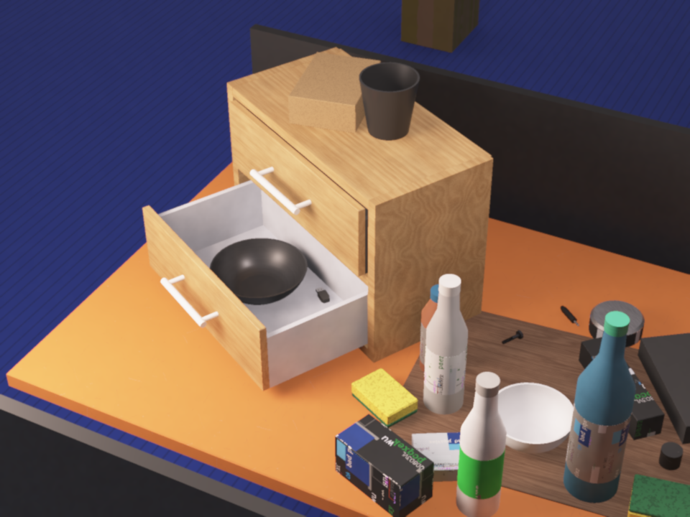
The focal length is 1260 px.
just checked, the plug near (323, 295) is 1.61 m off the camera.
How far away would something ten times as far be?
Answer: 16.1 m
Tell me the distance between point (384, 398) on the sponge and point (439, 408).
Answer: 0.06 m
